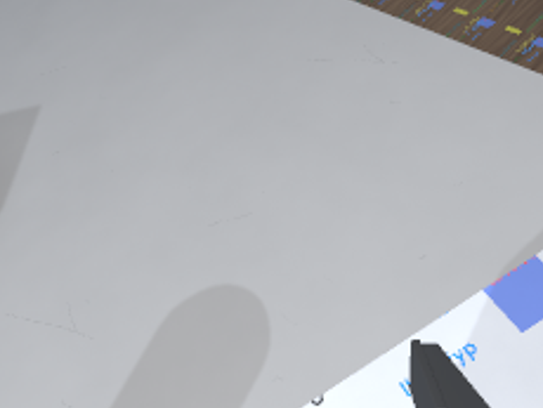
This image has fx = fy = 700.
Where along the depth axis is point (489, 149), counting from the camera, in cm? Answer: about 44.1 cm
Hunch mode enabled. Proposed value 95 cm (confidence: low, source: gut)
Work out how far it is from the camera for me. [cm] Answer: about 44.1 cm
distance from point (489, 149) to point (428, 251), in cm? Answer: about 8.3 cm
